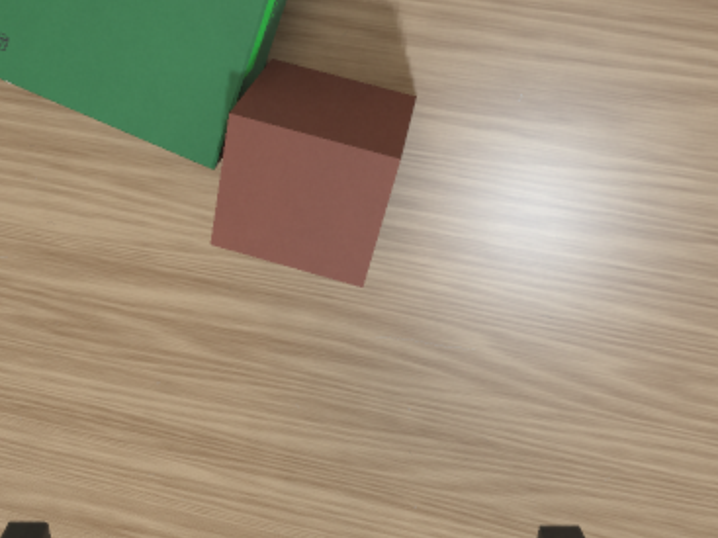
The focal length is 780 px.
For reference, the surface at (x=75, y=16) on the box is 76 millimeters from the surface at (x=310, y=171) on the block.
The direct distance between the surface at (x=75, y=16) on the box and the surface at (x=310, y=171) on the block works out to 76 millimeters.
